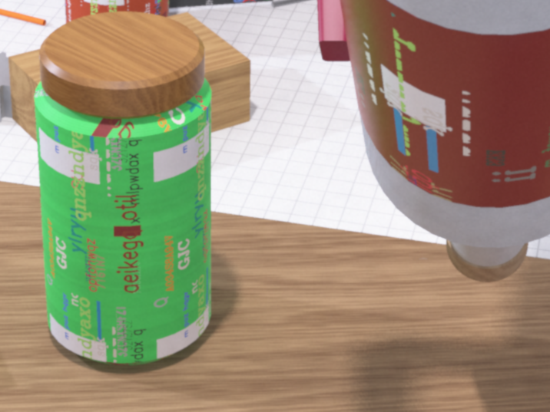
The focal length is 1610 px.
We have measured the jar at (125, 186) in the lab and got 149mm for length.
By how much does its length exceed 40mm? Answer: 109mm.
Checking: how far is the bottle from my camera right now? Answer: Around 353mm.
